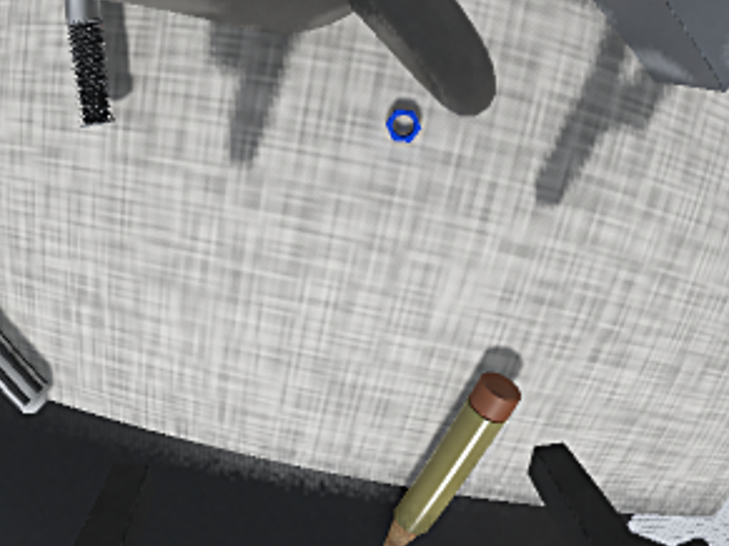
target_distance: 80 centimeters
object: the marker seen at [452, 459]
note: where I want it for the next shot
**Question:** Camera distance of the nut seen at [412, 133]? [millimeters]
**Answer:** Roughly 161 mm.

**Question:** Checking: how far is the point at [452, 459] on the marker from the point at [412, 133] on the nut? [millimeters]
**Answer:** Roughly 118 mm.

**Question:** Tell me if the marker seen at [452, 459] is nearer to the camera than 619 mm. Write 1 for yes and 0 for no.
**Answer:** 1

